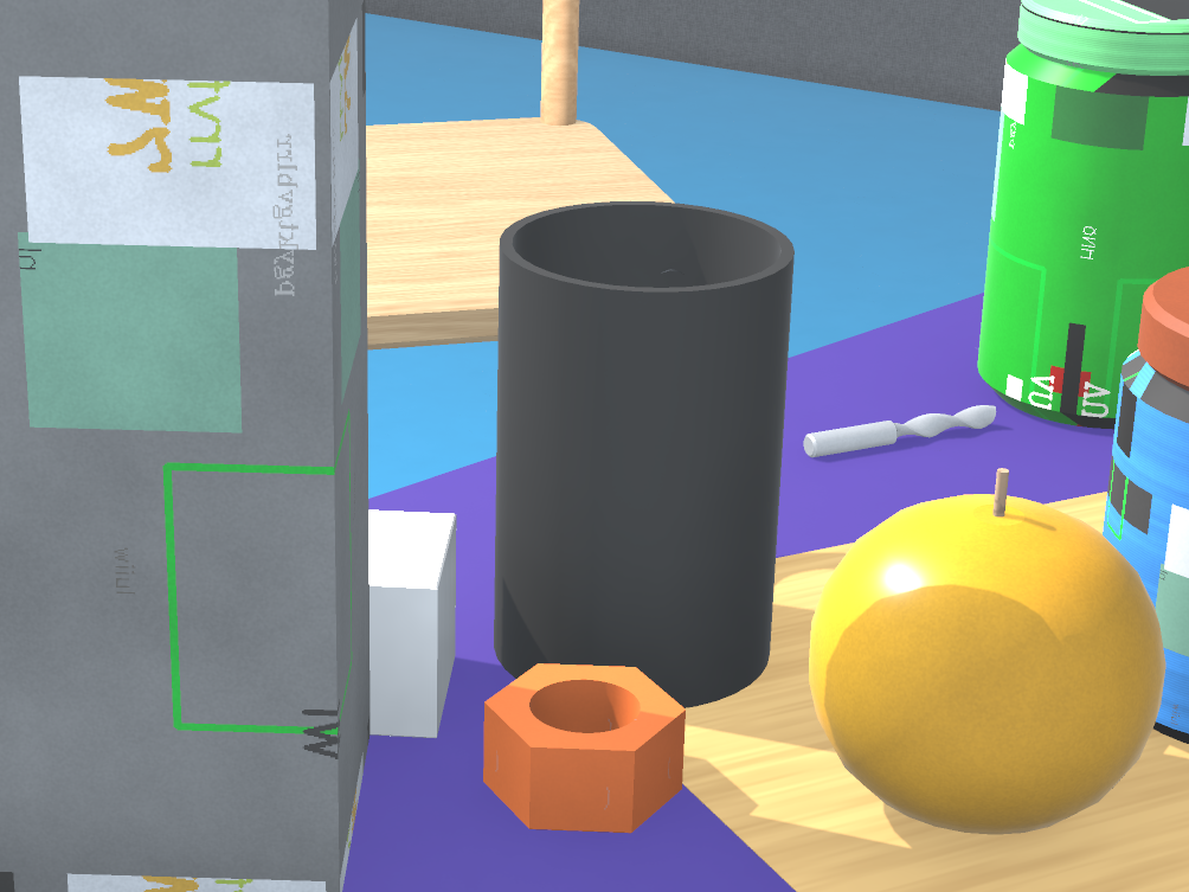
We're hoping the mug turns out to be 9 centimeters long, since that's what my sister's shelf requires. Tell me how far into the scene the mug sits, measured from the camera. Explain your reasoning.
True size ~ 11.5 cm
Endpoints: (621, 666), (650, 202)
Apparent size = sqrt((650 - 621)**2 + (666 - 202)**2) = 465 px
Focal length ~ 2470 px
Distance = focal length * true size / apparent size = 2470 * 11.5 / 465 = 61.1 cm
